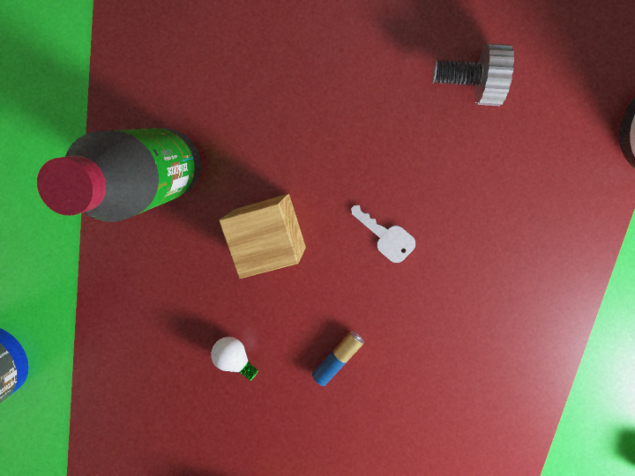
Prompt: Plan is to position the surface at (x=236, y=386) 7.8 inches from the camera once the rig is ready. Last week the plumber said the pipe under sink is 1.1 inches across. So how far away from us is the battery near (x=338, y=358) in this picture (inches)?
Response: 15.2 inches.

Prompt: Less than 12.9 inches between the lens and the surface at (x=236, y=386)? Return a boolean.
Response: False

